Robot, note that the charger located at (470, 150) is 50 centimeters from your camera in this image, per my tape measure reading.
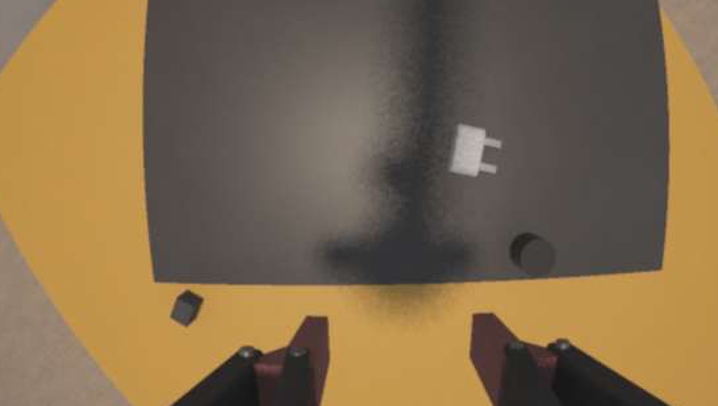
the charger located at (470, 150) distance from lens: 50 centimeters
